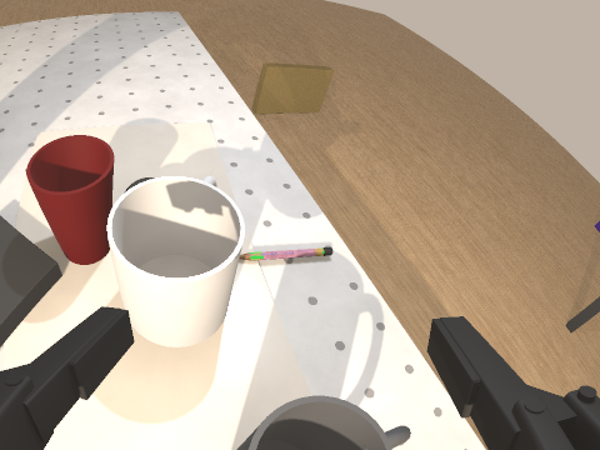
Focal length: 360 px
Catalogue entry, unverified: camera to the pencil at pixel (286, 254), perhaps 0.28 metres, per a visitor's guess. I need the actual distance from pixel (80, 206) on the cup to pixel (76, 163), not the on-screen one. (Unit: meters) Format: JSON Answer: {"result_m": 0.062}
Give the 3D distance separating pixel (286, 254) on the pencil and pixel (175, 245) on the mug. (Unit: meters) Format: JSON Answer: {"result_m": 0.103}
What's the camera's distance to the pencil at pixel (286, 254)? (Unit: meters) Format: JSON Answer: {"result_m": 0.336}
